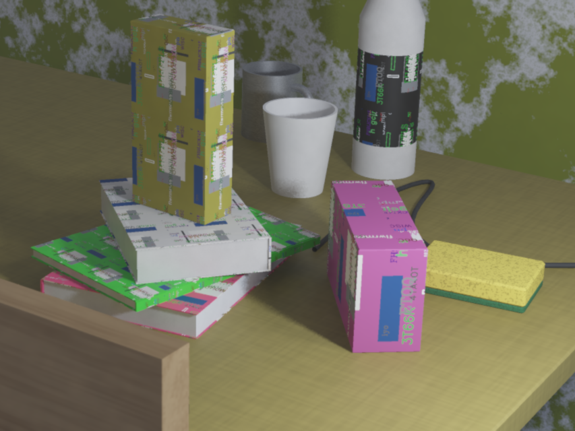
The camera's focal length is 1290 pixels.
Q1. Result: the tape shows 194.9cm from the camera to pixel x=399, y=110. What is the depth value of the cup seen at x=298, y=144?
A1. 185.8cm

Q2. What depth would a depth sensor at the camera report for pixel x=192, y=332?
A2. 147cm

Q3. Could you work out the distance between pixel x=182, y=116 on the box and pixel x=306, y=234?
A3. 24.1cm

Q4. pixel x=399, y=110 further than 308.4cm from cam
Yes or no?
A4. no

